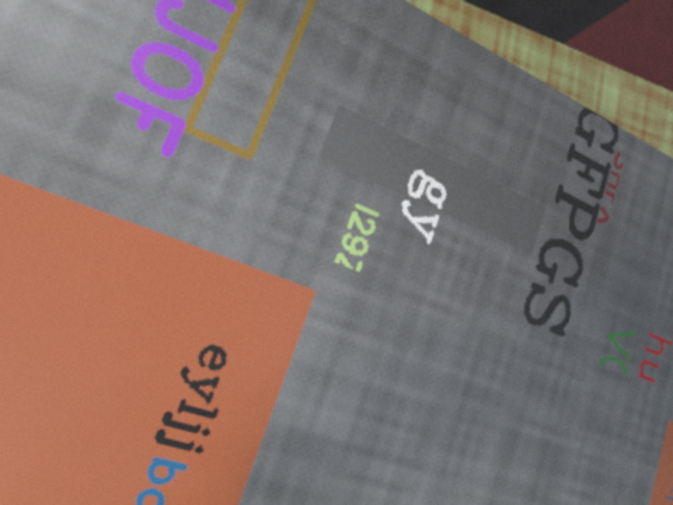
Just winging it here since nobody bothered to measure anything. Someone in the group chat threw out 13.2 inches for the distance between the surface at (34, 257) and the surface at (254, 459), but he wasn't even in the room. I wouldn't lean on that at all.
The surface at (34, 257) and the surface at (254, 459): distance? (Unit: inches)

roughly 3.2 inches

